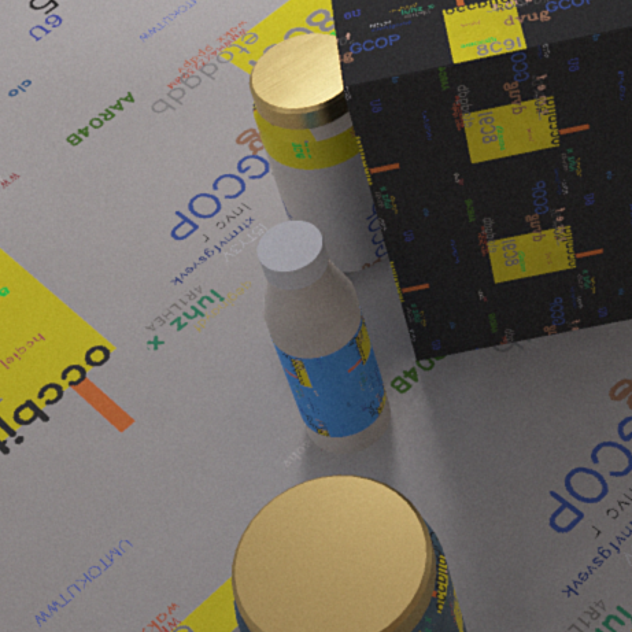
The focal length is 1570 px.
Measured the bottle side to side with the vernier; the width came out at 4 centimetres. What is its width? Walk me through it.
Actual size: about 4.0 cm (your figure)
Answer: 4.0 cm
